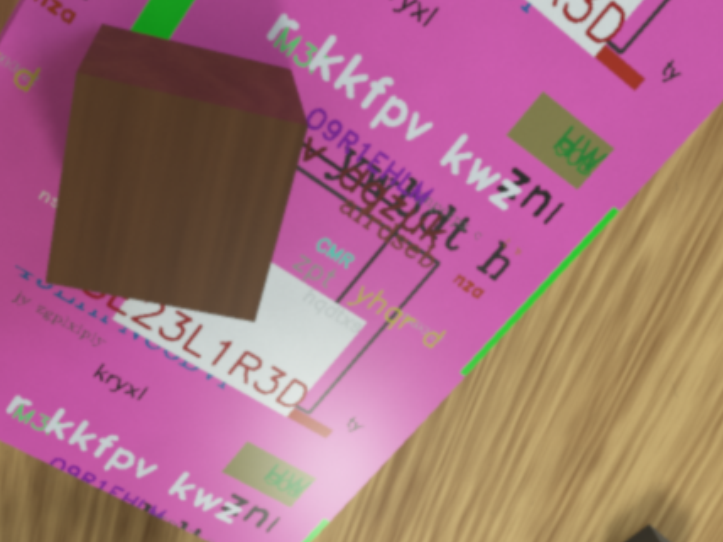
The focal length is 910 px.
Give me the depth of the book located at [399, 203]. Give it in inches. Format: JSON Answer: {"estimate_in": 8.9}
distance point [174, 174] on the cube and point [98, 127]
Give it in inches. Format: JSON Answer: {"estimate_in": 0.6}
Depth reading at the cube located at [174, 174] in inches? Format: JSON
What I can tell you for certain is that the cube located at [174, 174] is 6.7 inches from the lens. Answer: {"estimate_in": 6.7}
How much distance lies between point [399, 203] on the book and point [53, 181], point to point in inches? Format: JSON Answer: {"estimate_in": 3.3}
